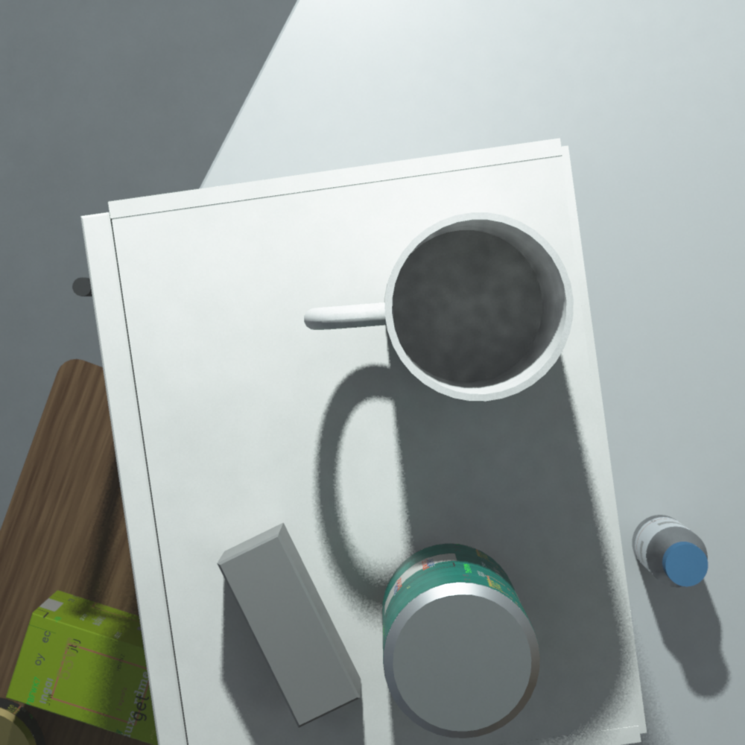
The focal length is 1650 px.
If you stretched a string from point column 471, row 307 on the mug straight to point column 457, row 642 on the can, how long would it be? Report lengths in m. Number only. 0.183
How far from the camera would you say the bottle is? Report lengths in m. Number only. 1.16
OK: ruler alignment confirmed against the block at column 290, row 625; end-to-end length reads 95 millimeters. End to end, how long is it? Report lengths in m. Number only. 0.095
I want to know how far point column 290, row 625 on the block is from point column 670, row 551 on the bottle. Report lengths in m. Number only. 0.488
